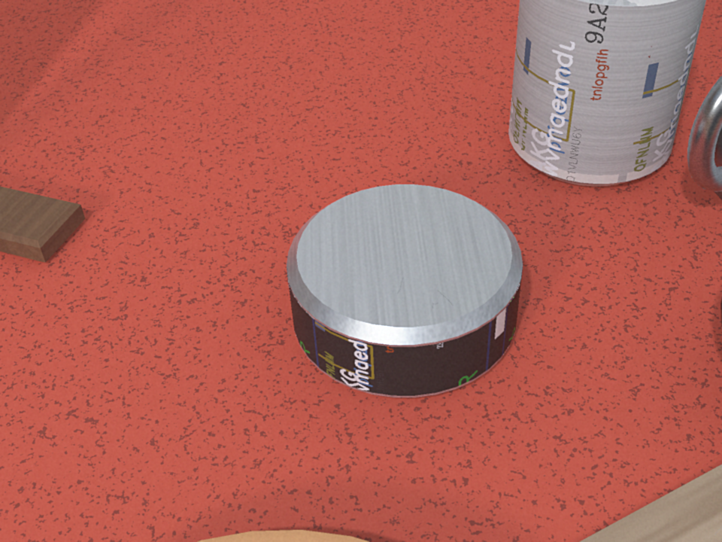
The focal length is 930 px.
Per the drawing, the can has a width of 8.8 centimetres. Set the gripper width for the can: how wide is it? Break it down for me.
Real span ≈ 8.8 cm, as given
Answer: 8.8 cm
